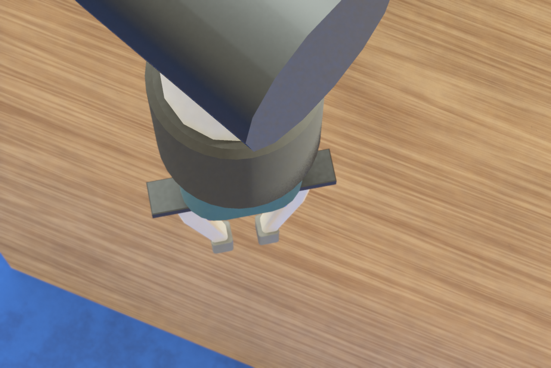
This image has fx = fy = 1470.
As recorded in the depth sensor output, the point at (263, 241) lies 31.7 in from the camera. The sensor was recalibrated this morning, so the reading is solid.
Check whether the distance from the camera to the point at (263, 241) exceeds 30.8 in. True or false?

true

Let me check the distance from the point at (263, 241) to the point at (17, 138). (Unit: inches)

19.3 in

